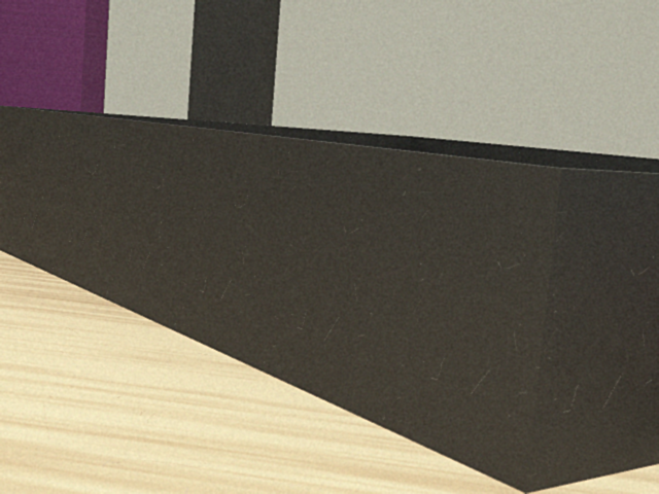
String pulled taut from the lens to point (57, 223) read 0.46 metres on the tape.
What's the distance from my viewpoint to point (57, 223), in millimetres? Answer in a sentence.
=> The camera is separated from point (57, 223) by 460 millimeters.
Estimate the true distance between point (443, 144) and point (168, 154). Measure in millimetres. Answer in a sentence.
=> The straight-line distance between point (443, 144) and point (168, 154) is 340 millimeters.
